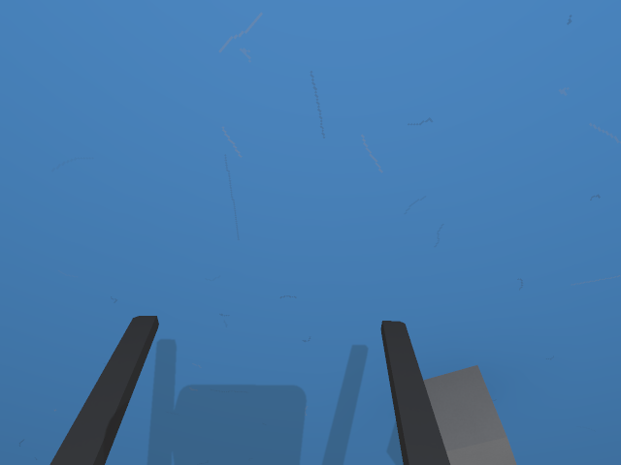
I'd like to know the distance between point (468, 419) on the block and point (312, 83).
0.13 m

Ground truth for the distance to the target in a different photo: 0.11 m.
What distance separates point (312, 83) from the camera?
0.11 m

